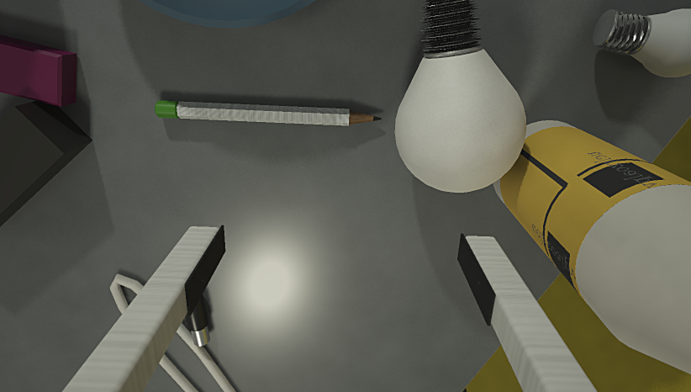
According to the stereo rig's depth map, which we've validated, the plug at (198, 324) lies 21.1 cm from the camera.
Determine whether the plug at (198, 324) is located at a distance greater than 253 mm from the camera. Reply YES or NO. NO
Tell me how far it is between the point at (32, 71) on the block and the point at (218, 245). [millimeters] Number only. 118
